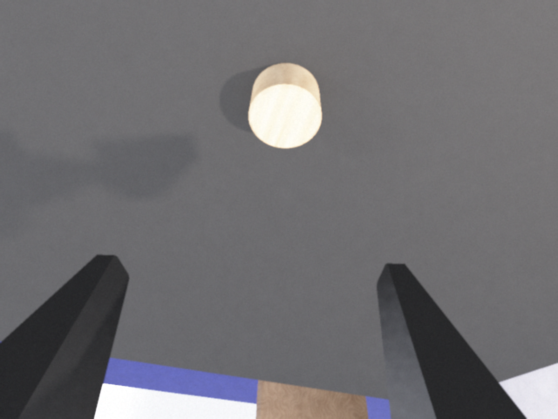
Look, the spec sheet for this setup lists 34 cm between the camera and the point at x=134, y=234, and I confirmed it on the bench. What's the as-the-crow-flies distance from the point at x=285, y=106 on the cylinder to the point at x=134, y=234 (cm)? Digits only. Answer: 22
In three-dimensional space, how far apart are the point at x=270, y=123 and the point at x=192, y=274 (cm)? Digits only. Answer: 25
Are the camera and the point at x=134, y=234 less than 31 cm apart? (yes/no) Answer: No.
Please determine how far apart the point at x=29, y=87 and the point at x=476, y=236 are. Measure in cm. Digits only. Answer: 38
